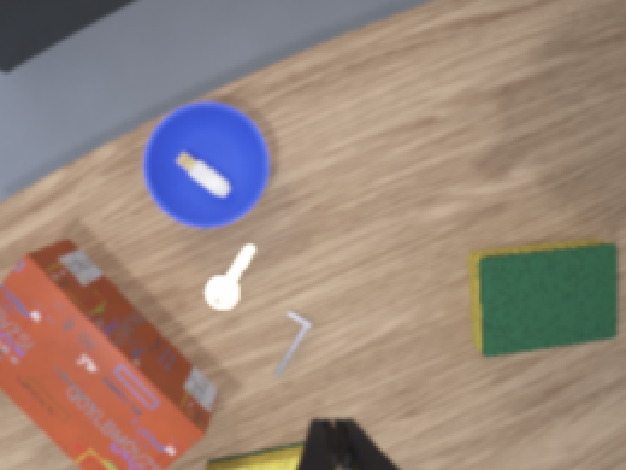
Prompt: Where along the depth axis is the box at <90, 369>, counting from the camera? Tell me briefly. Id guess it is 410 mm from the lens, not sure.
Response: The distance from the camera to the box at <90, 369> is 337 mm.

